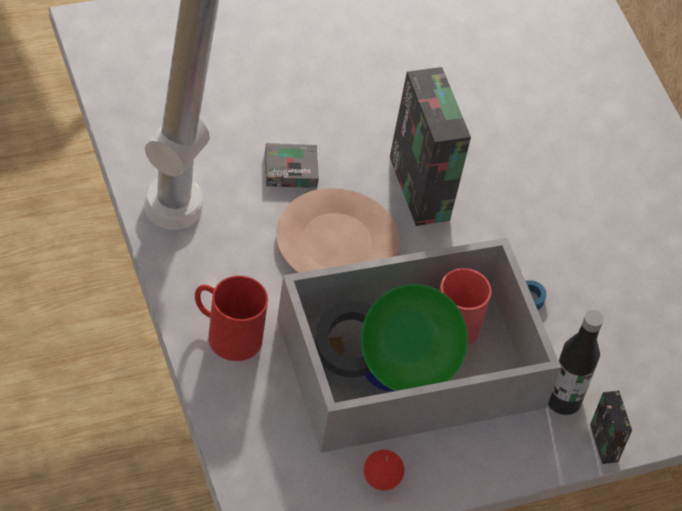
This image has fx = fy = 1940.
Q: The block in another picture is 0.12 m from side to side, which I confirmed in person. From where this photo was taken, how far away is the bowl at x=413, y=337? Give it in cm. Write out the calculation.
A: Physical span ≈ 16.8 cm
Endpoints: (361, 345), (466, 325)
Span in the image = √((466 − 361)² + (345 − 325)²) = 107 px
Depth = focal length × physical span / span in the image = 1940 × 16.8 / 107 = 304.6 cm
